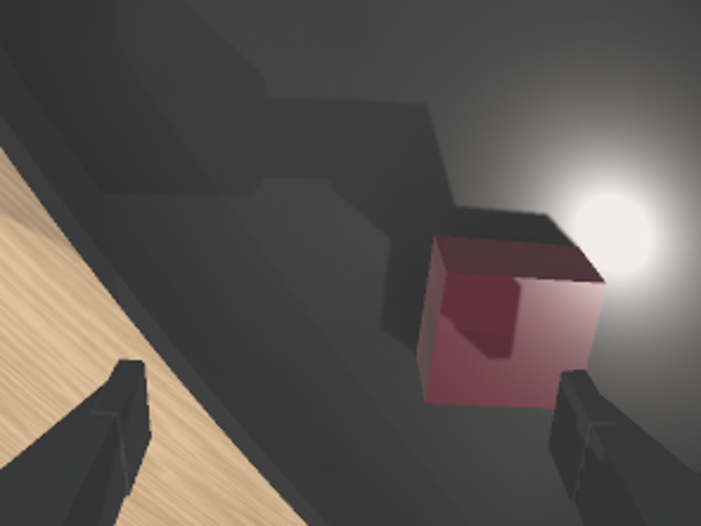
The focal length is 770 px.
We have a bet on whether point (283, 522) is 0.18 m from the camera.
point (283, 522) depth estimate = 0.246 m.
